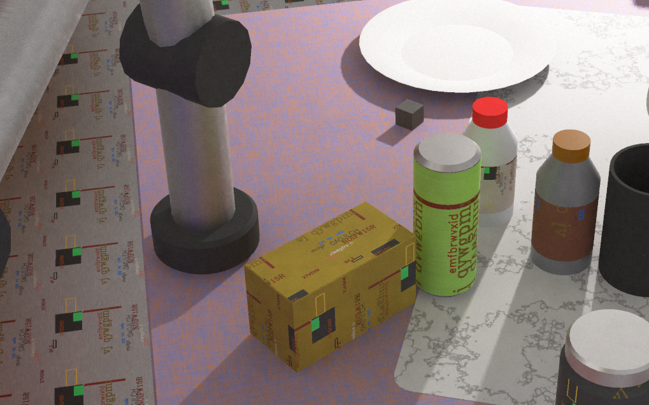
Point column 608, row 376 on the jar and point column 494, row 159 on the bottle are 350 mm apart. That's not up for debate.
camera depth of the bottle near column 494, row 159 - 1121 mm.
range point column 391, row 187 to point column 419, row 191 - 183 mm.
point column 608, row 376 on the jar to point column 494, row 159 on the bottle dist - 350 mm.
